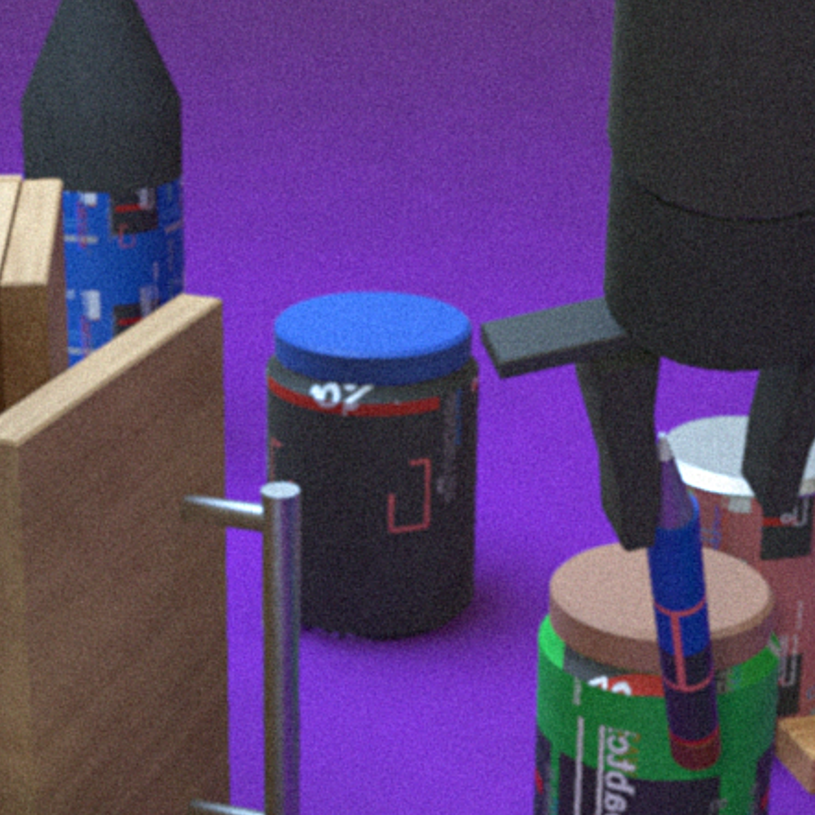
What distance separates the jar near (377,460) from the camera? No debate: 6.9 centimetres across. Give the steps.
Actual size = 6.9 cm, as given
Endpoints: (268, 466), (476, 466)
Apparent size = 476 - 268 = 208 px
Focal length: about 2110 px
Depth = focal length * actual size / apparent size = 2110 * 6.9 / 208 = 70.0 cm
